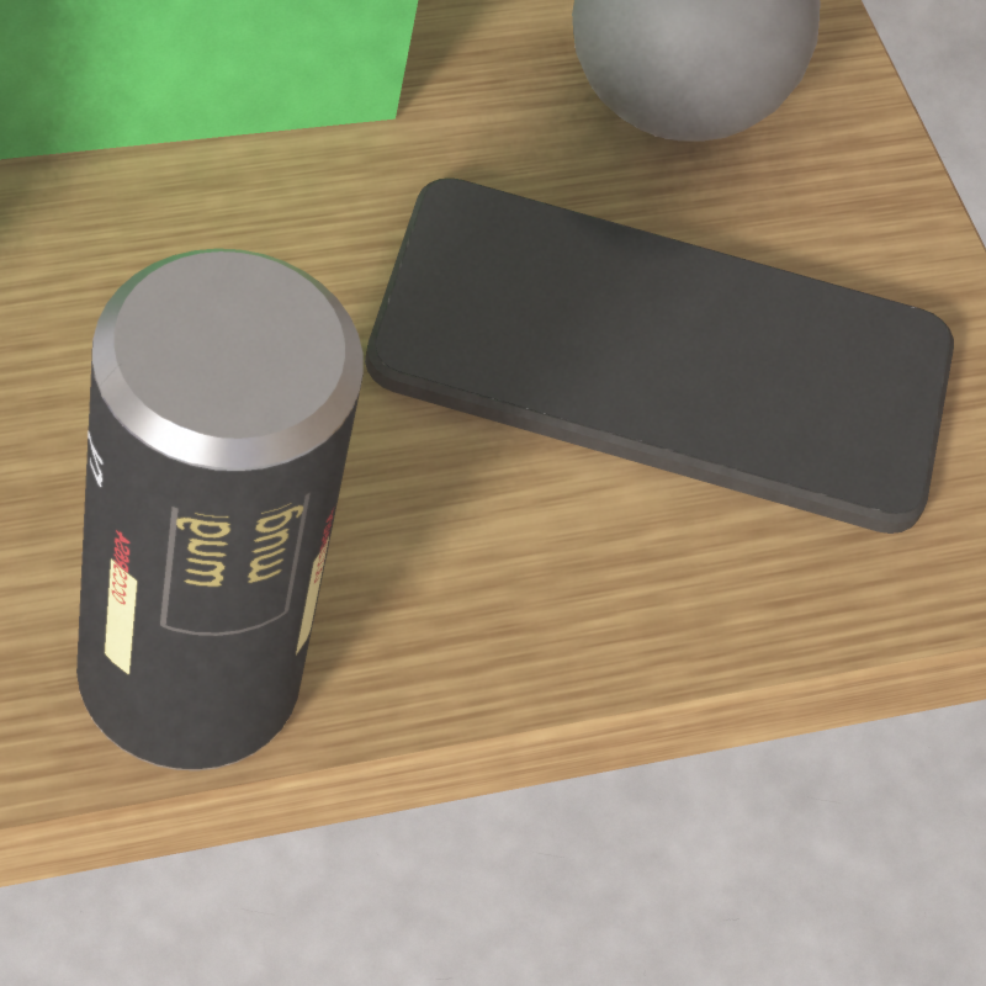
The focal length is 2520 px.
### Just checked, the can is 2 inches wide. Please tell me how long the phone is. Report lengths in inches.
5.7 inches

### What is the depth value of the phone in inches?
25.6 inches

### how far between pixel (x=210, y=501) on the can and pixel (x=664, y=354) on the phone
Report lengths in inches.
8.1 inches

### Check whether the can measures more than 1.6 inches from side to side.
Yes

